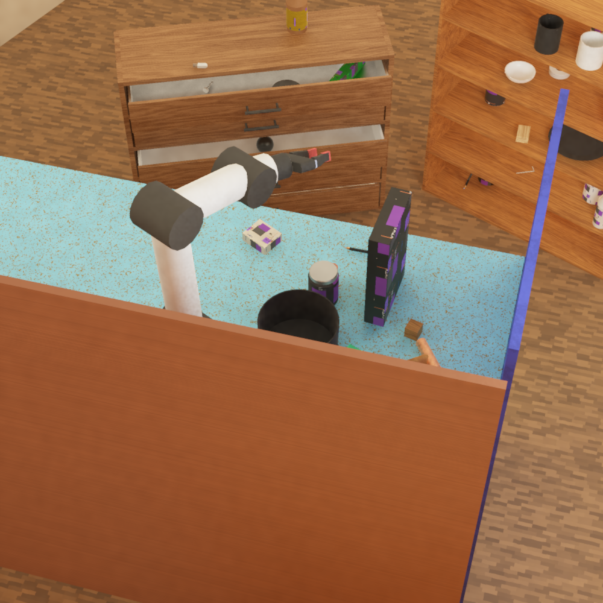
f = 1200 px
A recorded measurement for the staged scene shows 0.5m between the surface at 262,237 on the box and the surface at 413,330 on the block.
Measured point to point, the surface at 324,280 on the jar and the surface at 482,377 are 0.8m apart.
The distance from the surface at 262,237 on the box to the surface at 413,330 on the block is 0.5m.
